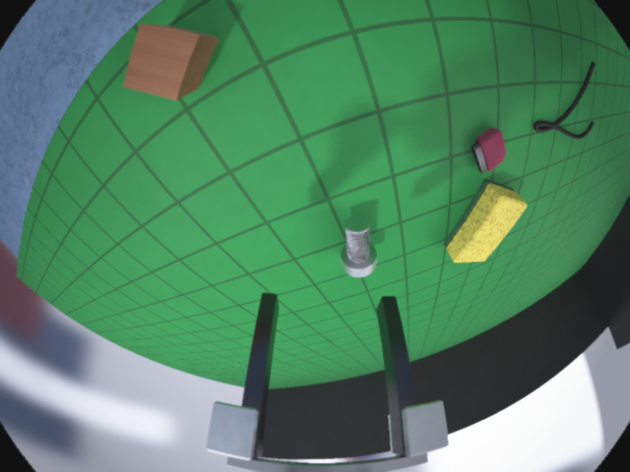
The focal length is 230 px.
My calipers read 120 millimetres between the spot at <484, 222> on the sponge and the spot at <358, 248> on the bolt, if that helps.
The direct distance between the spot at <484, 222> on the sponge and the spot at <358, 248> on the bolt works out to 120 millimetres.
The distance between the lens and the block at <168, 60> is 61 millimetres.
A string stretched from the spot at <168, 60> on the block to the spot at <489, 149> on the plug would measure 207 millimetres.
